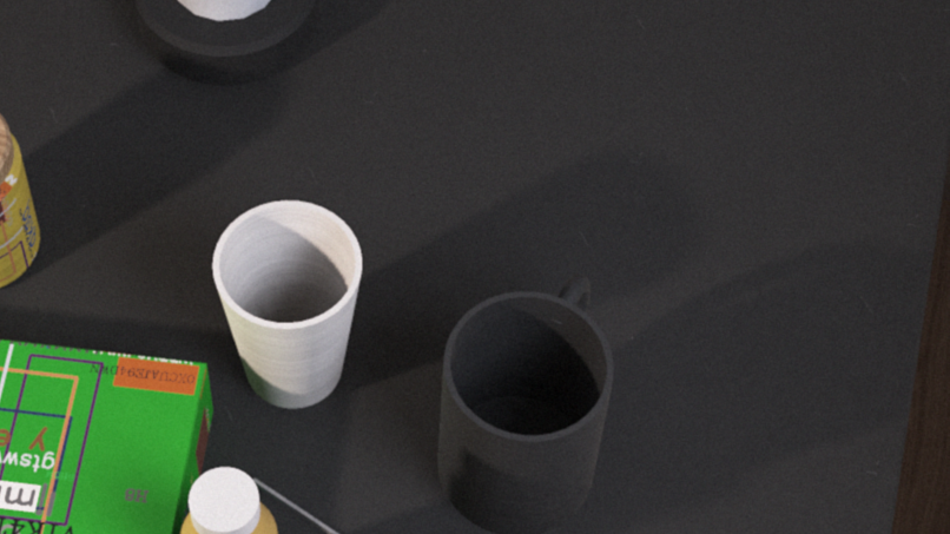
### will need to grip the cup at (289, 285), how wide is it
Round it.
It measures about 7cm.

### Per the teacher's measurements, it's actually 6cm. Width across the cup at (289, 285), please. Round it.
6cm wide.

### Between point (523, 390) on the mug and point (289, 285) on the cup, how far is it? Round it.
It comes to 12cm.

